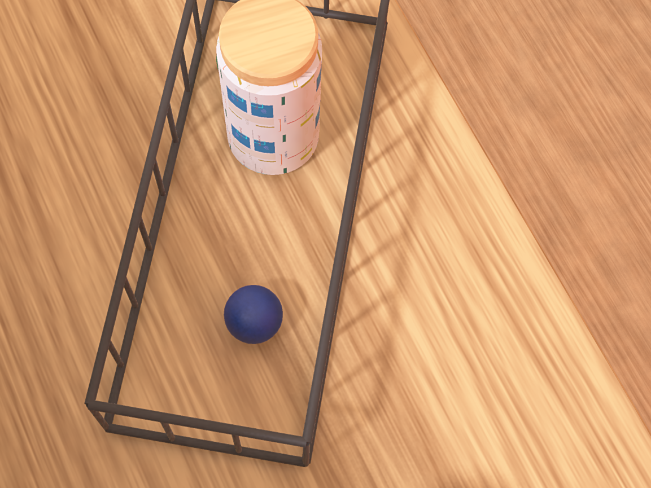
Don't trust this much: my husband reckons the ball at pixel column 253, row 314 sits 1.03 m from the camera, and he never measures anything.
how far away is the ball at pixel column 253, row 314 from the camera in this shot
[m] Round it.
about 0.8 m

